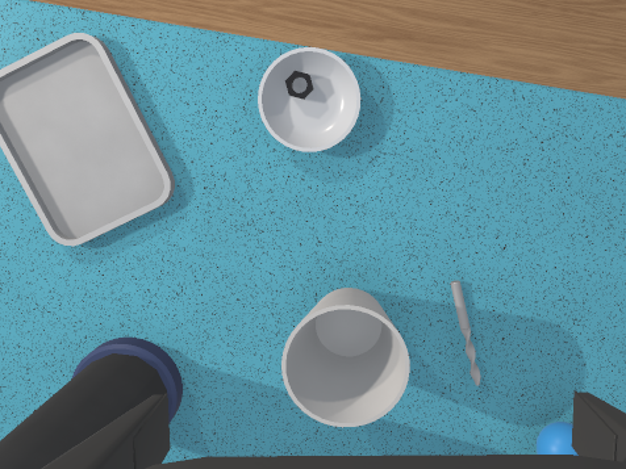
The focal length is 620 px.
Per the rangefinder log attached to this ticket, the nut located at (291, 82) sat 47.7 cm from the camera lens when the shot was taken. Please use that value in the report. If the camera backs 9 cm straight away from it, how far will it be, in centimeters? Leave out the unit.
56.7

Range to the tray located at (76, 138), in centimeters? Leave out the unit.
51

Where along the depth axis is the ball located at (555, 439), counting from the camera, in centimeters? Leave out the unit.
48.8

